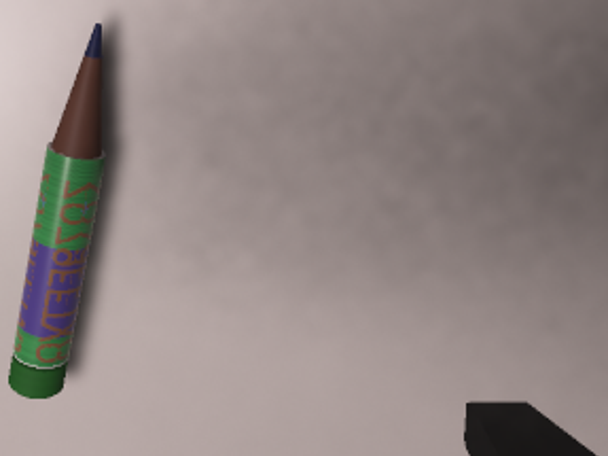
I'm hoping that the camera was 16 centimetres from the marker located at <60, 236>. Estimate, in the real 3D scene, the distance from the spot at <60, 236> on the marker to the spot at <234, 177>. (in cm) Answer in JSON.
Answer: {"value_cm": 4.5}
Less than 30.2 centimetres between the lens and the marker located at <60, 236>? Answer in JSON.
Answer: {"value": true}
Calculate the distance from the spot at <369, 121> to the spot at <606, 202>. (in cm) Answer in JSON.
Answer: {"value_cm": 6.5}
